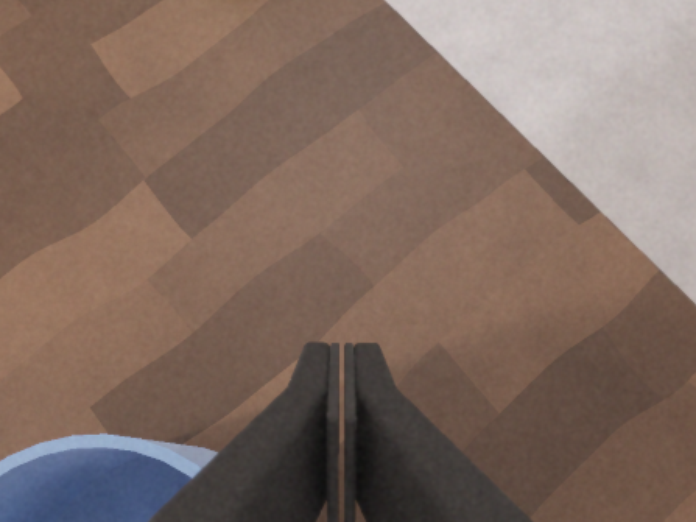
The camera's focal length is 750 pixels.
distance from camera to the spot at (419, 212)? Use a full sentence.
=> The camera is separated from the spot at (419, 212) by 28.3 centimeters.
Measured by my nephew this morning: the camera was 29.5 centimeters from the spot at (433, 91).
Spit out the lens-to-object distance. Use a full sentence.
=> Relative to the camera, the spot at (433, 91) sits at a depth of 29.5 centimeters.
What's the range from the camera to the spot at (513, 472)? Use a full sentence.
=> The depth of the spot at (513, 472) is 25.7 centimeters.
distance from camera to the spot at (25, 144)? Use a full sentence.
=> The distance from the camera to the spot at (25, 144) is 29 centimeters.
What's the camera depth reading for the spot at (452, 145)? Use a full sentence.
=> The camera is separated from the spot at (452, 145) by 28.9 centimeters.
